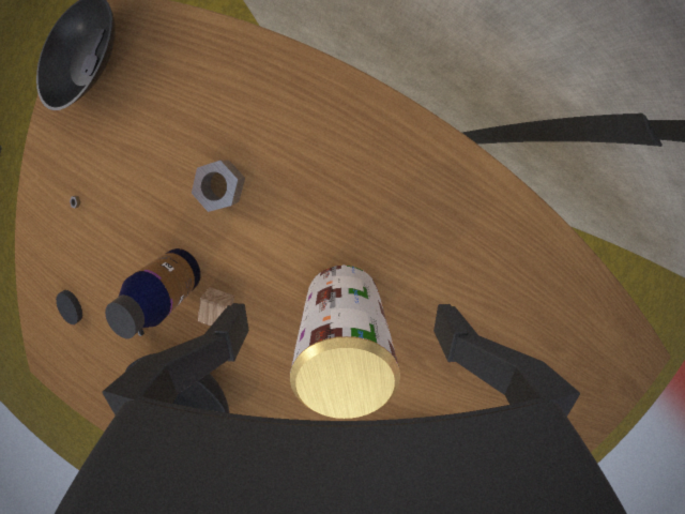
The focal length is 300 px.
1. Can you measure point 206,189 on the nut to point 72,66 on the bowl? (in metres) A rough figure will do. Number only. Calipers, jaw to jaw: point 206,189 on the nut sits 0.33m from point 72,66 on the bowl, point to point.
0.33
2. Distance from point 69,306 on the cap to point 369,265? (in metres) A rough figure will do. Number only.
0.52
